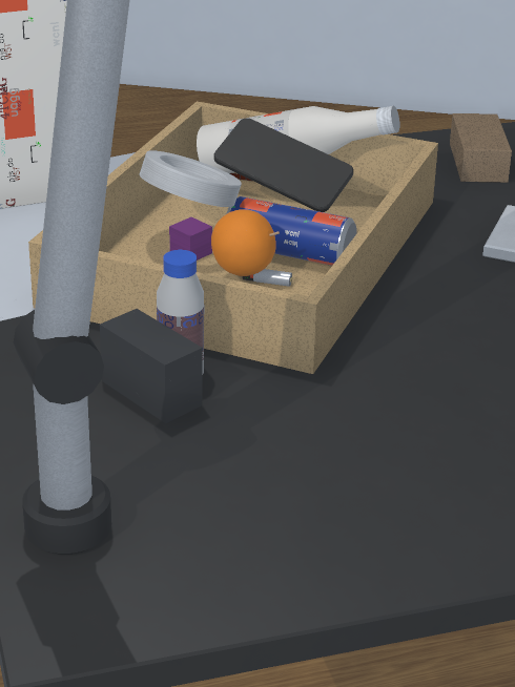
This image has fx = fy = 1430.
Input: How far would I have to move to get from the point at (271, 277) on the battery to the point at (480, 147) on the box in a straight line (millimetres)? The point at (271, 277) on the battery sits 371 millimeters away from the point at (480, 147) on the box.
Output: 371
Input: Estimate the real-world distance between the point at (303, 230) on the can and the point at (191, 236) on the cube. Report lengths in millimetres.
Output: 117
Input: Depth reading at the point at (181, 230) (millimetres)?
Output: 1502
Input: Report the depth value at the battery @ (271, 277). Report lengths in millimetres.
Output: 1465
